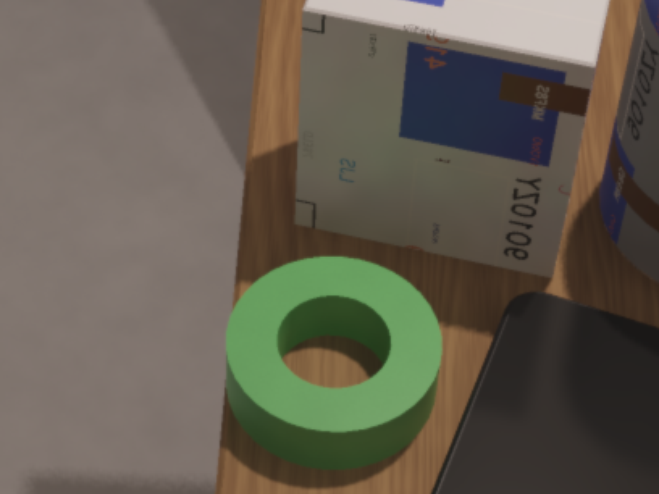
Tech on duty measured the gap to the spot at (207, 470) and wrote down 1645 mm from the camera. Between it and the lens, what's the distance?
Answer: 1645 mm
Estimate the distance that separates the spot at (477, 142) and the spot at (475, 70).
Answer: ~38 mm
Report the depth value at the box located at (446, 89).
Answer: ~703 mm
